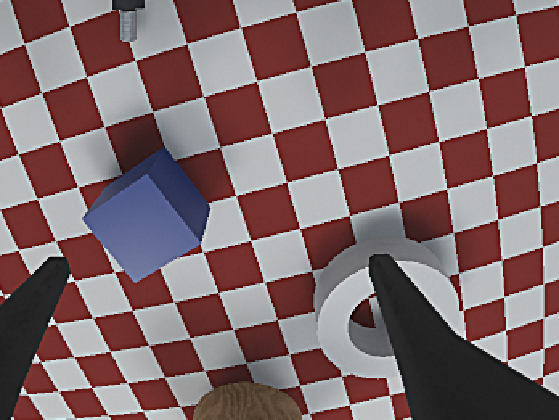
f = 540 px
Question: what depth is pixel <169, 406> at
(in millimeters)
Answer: 238 millimeters

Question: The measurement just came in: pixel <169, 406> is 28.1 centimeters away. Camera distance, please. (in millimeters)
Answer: 281 millimeters

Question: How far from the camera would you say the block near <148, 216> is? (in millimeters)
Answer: 196 millimeters

